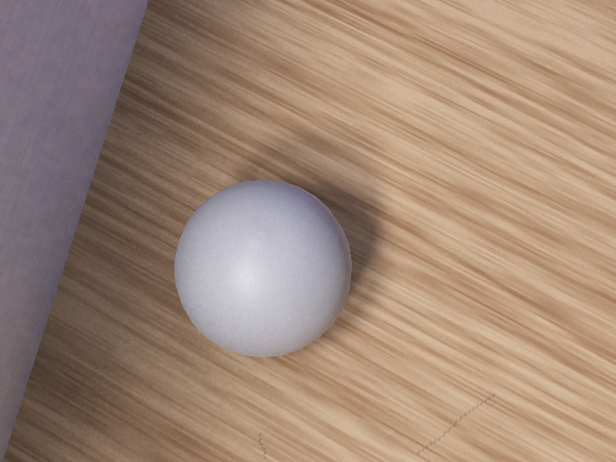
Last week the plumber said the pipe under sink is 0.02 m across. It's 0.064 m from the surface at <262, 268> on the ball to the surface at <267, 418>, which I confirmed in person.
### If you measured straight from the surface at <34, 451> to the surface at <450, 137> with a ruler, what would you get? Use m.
0.181

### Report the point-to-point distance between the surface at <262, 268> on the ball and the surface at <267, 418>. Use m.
0.064

